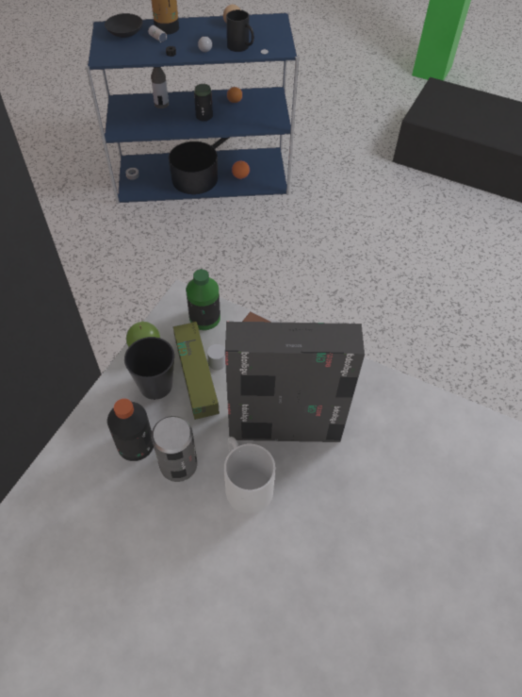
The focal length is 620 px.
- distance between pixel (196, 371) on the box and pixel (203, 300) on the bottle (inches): 5.4
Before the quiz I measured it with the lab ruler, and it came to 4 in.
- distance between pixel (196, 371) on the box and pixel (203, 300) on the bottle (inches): 4
